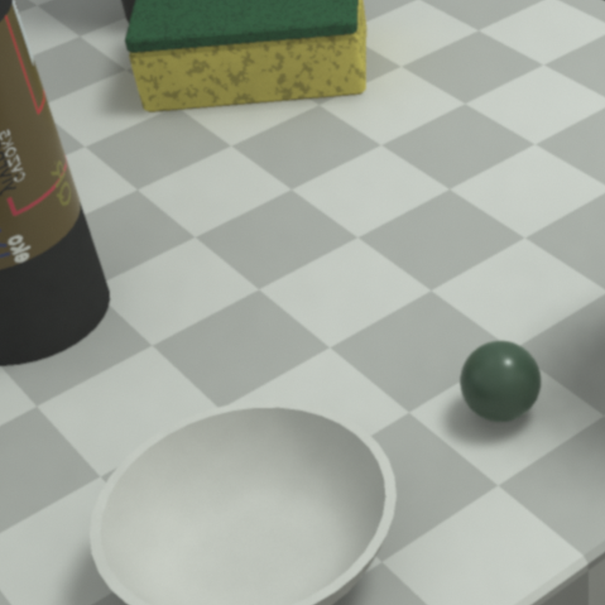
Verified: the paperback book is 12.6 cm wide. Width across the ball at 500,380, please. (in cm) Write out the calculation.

Depth ≈ 41.5 cm
Edges: (460, 380), (539, 380)
Size in the image = 539 − 460 = 79 px
Focal length ≈ 1340 px
Actual size = depth × size in the image ÷ focal length = 41.5 × 79 ÷ 1340 = 2.4 cm
